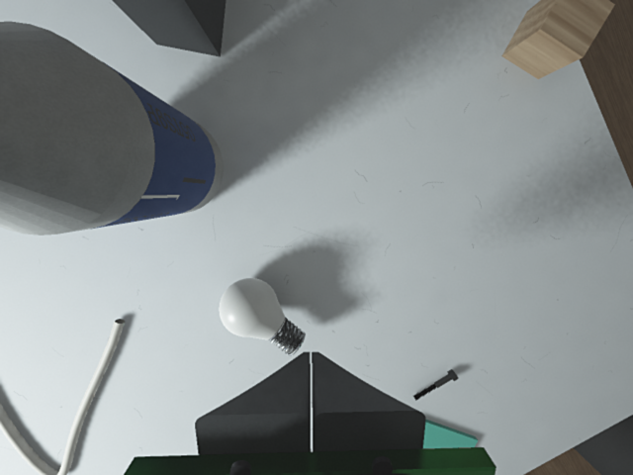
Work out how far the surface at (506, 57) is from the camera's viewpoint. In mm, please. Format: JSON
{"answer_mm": 158}
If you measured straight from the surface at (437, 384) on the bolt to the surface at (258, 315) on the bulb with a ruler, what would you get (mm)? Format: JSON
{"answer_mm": 136}
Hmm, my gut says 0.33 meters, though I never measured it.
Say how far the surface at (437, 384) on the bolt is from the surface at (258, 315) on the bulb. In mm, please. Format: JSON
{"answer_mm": 136}
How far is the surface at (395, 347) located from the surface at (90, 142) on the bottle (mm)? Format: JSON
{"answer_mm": 191}
